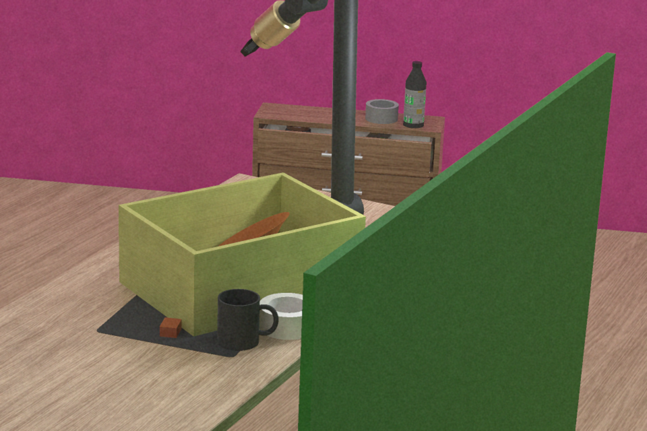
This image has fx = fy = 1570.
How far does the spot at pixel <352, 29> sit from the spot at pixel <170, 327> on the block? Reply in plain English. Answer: Straight-line distance, the spot at pixel <170, 327> on the block to the spot at pixel <352, 29>: 74 centimetres.
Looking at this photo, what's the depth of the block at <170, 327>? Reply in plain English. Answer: Along the camera's viewing axis, the block at <170, 327> is 300 centimetres out.
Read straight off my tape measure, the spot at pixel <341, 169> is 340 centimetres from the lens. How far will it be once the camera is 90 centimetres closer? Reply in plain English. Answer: It works out to 250 centimetres.
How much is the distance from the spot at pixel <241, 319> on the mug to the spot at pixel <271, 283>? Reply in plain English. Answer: Going straight from the spot at pixel <241, 319> on the mug to the spot at pixel <271, 283> covers 17 centimetres.
